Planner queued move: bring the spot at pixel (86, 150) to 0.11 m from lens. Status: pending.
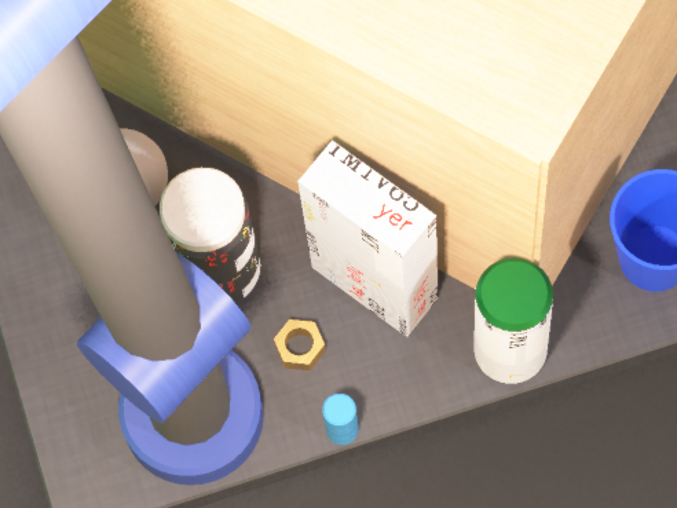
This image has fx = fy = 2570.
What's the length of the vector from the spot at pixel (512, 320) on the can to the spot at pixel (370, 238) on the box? The vector from the spot at pixel (512, 320) on the can to the spot at pixel (370, 238) on the box has a length of 0.11 m.
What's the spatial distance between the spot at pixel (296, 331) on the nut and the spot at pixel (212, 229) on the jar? Going straight from the spot at pixel (296, 331) on the nut to the spot at pixel (212, 229) on the jar covers 0.14 m.
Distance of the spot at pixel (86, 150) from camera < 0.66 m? no
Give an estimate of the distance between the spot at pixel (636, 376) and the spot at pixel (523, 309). Between the spot at pixel (636, 376) and the spot at pixel (523, 309), the distance is 0.99 m.
